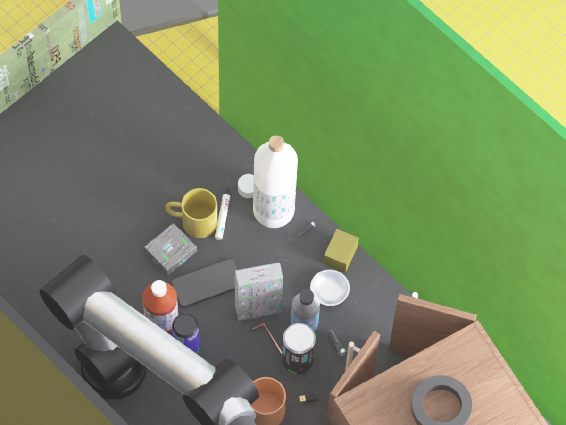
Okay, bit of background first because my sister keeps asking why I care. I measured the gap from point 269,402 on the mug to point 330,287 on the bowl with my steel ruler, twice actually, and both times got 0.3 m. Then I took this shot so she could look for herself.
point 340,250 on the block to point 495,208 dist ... 0.4 m
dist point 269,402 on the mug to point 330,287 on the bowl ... 0.3 m
